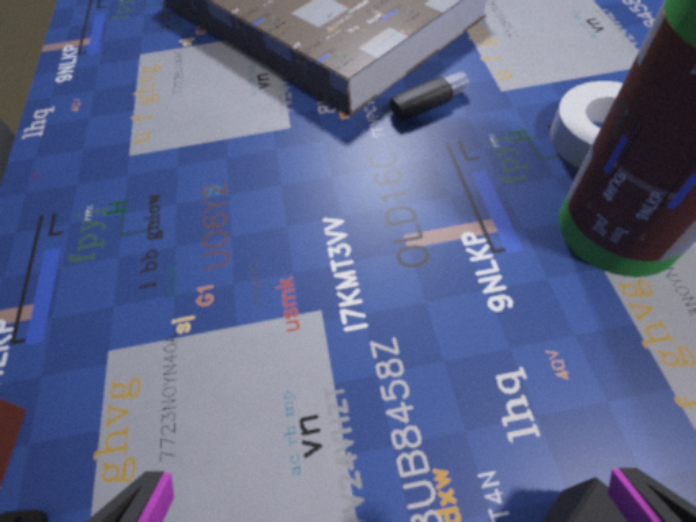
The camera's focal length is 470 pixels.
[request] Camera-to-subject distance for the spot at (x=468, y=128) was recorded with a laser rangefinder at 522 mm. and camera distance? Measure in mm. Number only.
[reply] 522
